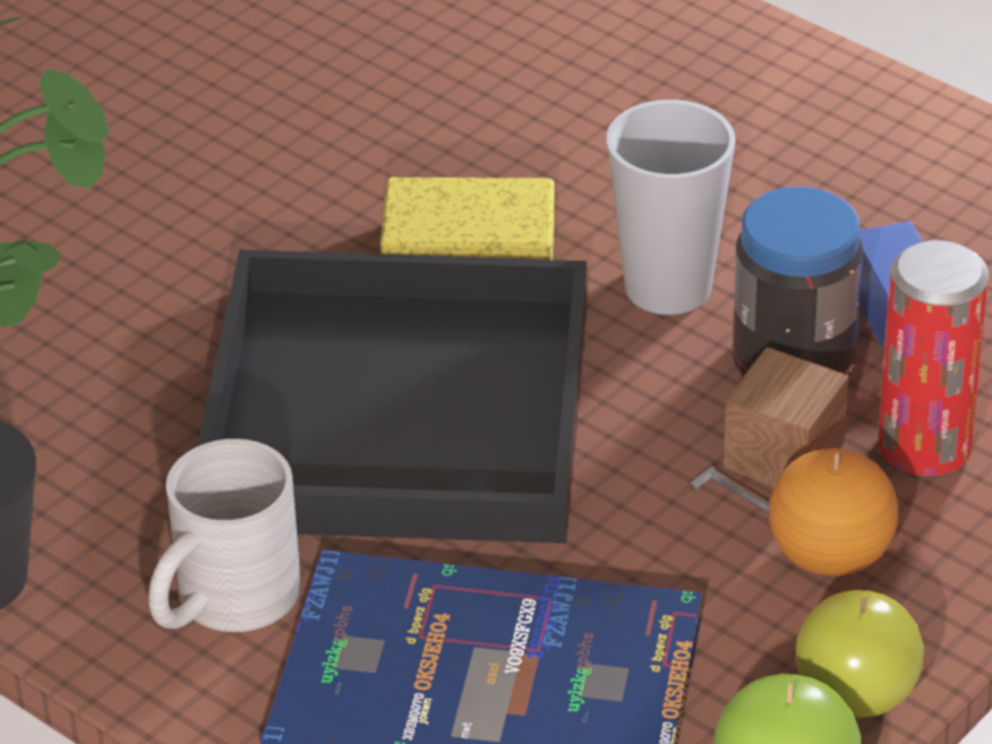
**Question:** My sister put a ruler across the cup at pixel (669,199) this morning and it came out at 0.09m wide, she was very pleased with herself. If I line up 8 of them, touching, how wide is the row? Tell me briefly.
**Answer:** It works out to 0.72m.

